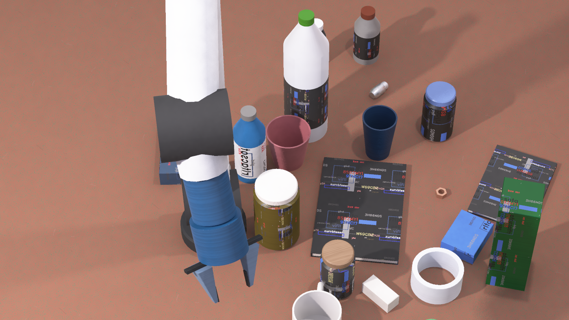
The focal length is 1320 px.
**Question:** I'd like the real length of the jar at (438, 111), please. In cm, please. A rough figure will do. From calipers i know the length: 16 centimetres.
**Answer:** 16 centimetres

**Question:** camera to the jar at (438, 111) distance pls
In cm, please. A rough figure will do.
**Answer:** 328 centimetres

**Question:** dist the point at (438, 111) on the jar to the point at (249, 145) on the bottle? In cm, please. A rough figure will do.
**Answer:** 49 centimetres

